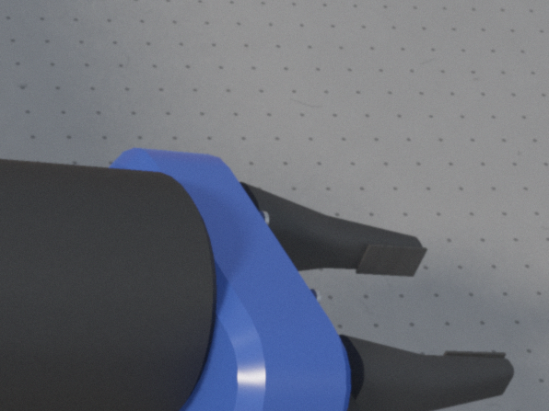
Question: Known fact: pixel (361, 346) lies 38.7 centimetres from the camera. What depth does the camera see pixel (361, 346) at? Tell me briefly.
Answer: The depth of pixel (361, 346) is 38.7 centimetres.

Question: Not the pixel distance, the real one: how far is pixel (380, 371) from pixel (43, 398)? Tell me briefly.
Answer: The 3D distance between pixel (380, 371) and pixel (43, 398) comes to 7.3 centimetres.

